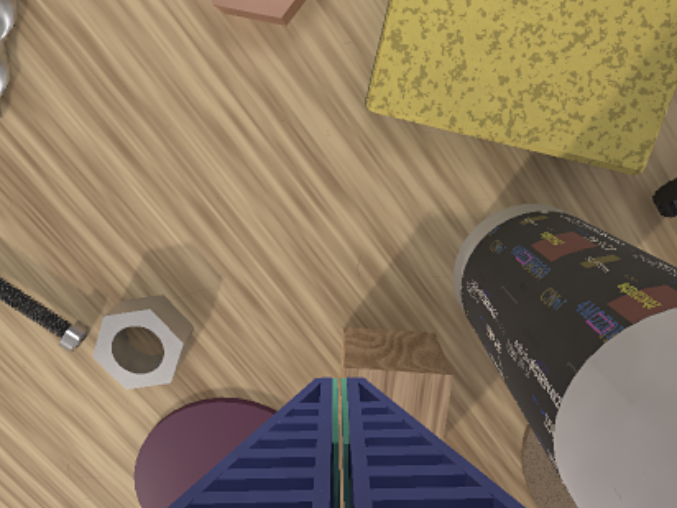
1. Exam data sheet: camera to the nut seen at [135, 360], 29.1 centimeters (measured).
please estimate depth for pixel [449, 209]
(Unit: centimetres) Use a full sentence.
The distance between the lens and pixel [449, 209] is 28 centimeters.
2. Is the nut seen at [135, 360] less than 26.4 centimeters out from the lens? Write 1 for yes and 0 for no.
0
